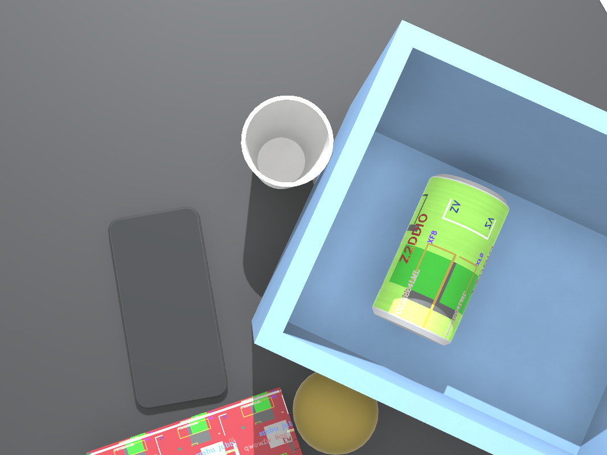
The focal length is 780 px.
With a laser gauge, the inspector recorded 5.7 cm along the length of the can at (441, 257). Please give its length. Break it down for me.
Real span = 5.7 cm (from the question)
So the length is 5.7 cm.
